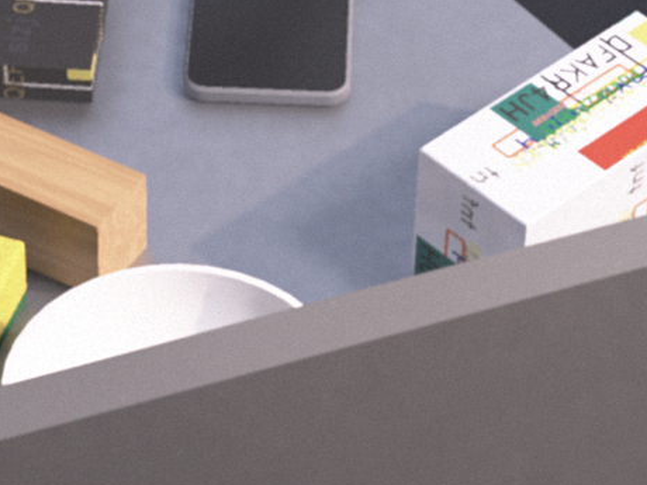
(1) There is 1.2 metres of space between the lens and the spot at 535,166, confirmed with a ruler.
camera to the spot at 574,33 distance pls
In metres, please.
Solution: Along the camera's viewing axis, the spot at 574,33 is 2.17 metres out.
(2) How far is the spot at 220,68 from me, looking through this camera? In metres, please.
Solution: The range from the camera to the spot at 220,68 is 1.32 metres.
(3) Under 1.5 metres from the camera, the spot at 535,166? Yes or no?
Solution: yes
